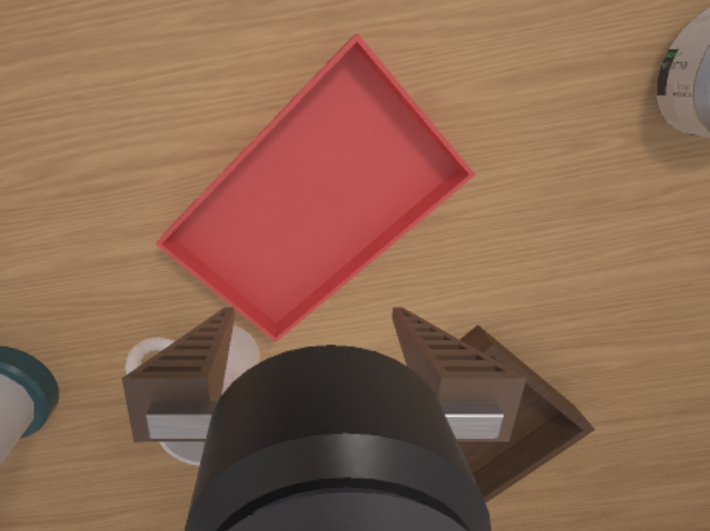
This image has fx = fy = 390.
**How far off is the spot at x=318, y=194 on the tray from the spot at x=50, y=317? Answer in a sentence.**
The Euclidean distance from the spot at x=318, y=194 on the tray to the spot at x=50, y=317 measures 244 millimetres.

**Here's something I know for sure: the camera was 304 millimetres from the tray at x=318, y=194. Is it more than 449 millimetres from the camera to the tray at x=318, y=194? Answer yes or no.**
No.

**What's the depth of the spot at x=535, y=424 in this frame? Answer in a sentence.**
The spot at x=535, y=424 is at a depth of 454 millimetres.

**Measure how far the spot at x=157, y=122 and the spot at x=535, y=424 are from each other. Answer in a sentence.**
Going straight from the spot at x=157, y=122 to the spot at x=535, y=424 covers 458 millimetres.

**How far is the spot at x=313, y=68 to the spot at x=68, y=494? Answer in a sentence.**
The segment joining the spot at x=313, y=68 and the spot at x=68, y=494 has a length of 513 millimetres.

